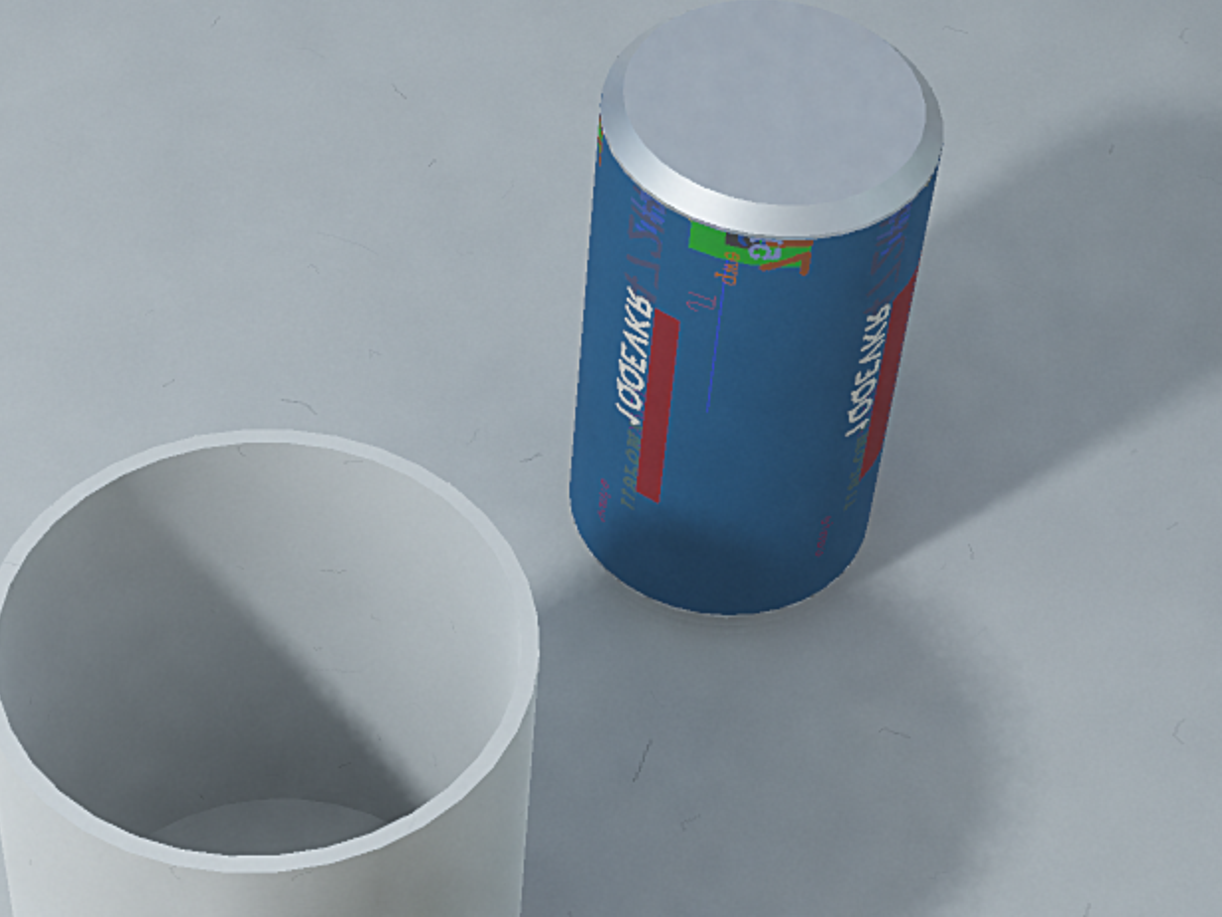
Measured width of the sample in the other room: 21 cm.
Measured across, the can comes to 6.4 cm.
